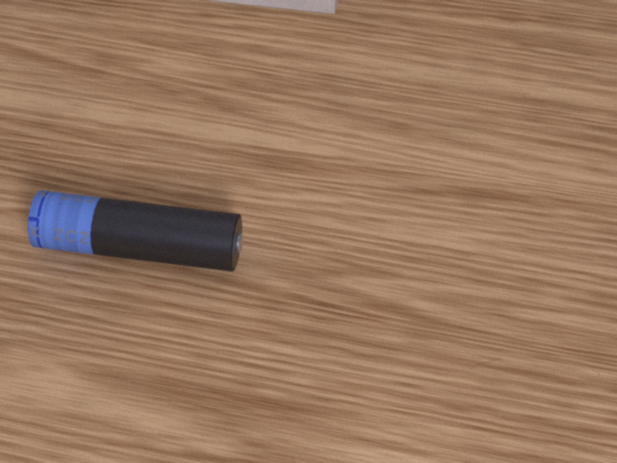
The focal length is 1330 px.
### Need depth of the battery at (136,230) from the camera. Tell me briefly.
About 0.412 m from the camera.

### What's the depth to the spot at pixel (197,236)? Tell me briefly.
0.41 m or so.

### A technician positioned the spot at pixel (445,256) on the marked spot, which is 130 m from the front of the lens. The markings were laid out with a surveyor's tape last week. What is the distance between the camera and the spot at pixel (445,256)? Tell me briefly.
I think there's been a mix-up: it looks like 0.427 m, not 130 m.

